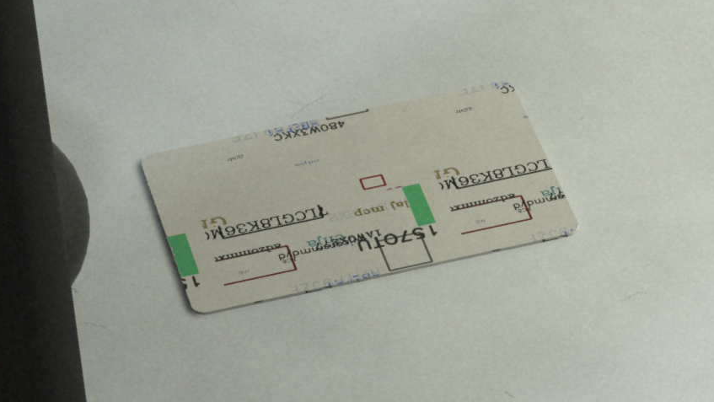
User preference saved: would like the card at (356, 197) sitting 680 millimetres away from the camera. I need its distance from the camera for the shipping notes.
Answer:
Roughly 824 millimetres from the viewpoint.
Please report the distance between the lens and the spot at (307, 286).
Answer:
The camera is 803 millimetres from the spot at (307, 286).
